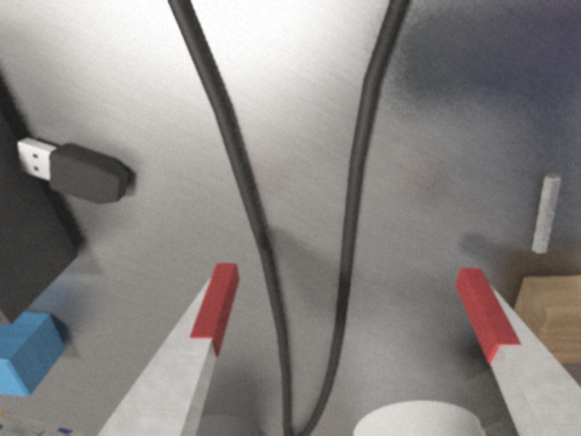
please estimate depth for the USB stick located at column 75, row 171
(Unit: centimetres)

13.1

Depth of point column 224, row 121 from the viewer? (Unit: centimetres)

12

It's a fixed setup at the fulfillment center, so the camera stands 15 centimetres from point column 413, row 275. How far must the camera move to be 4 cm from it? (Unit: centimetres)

11

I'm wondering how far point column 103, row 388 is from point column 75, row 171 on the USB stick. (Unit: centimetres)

15.7

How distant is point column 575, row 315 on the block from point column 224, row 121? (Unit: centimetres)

14.5

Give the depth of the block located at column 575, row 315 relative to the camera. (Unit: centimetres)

12.4

